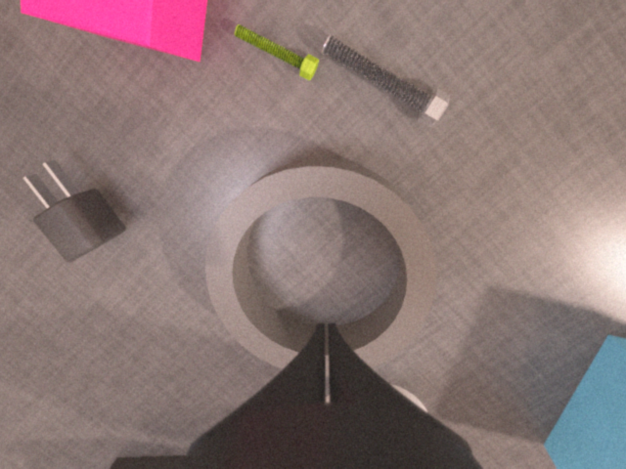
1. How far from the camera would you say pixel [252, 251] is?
Roughly 18.2 centimeters from the viewpoint.
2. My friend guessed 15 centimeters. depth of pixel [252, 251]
Approximately 18.2 centimeters.
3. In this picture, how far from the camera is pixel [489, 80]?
Pixel [489, 80] sits about 14.7 centimeters away.
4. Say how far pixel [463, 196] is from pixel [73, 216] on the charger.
Close to 17.1 centimeters.
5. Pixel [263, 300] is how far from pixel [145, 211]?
Just about 7.4 centimeters.
